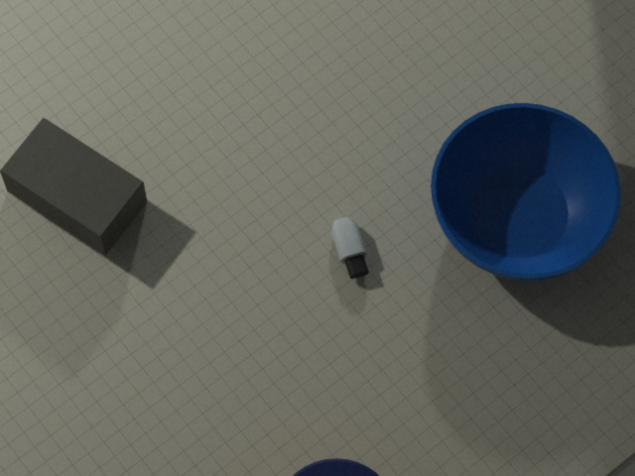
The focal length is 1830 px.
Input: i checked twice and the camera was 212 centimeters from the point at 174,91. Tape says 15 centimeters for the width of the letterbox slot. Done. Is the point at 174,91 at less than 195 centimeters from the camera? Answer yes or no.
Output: No.
